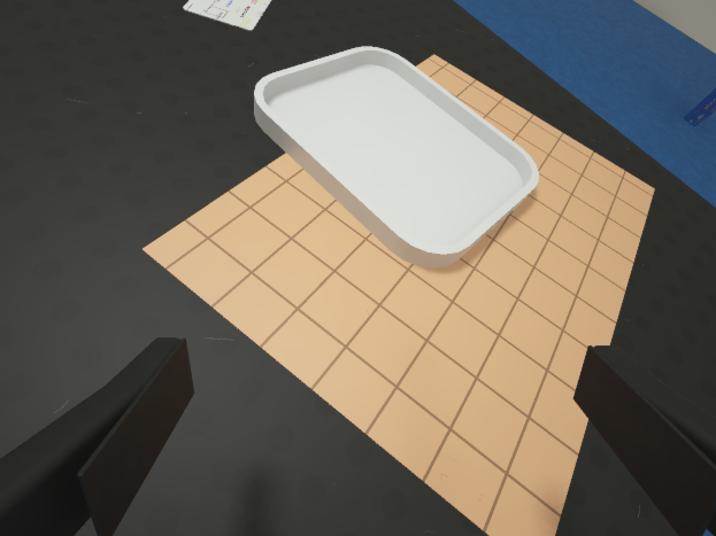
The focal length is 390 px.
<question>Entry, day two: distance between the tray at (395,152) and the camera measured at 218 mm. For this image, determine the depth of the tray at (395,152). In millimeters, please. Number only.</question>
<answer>218</answer>
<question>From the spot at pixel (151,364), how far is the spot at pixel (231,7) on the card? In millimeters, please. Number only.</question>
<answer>278</answer>
